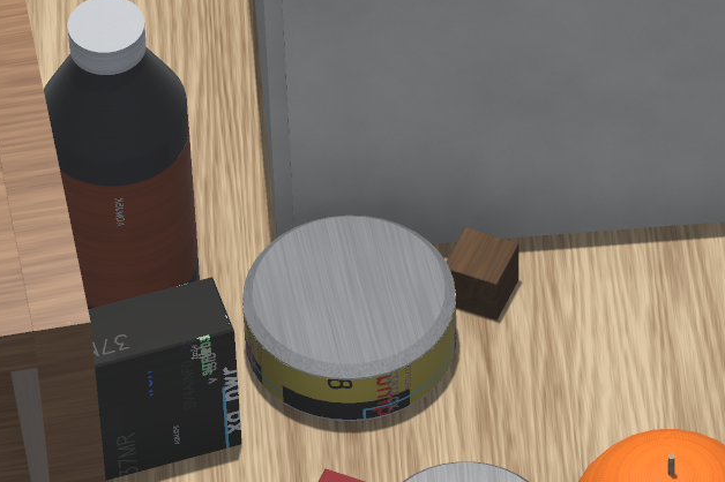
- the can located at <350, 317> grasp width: 8 centimeters.
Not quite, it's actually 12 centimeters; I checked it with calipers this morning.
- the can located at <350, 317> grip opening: 12 centimeters.
